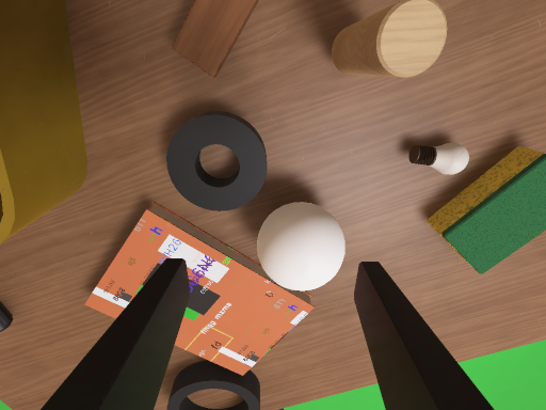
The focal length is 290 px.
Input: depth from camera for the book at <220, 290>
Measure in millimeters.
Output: 260 mm or so.
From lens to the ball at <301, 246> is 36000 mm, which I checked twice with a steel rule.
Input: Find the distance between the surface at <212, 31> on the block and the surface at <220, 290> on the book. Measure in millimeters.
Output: I get 200 mm.
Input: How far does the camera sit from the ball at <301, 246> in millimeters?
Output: I think there's been a mix-up: it looks like 190 mm, not 36000 mm.
